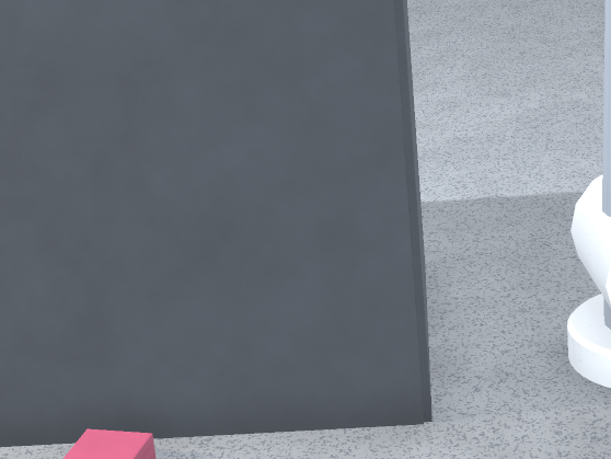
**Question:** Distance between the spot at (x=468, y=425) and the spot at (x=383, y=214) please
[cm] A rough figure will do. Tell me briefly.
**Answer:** roughly 18 cm

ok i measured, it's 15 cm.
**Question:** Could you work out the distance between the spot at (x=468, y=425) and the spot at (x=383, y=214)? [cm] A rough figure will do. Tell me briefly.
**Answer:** 15 cm

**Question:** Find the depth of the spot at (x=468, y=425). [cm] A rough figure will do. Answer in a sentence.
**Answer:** The depth is 105 cm.

